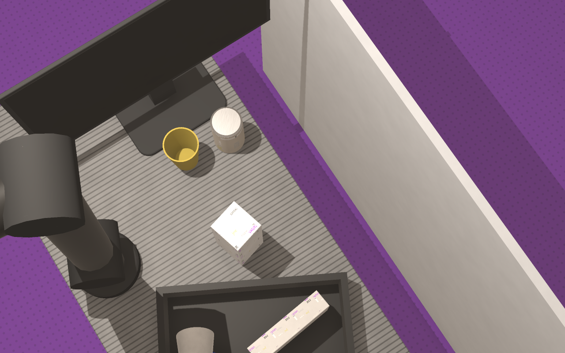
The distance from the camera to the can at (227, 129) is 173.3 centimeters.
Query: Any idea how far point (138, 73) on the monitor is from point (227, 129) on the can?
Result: 21.4 centimeters
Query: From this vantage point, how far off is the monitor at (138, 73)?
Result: 164.6 centimeters
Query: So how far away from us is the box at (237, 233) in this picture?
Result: 161.5 centimeters
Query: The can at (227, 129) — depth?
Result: 173.3 centimeters
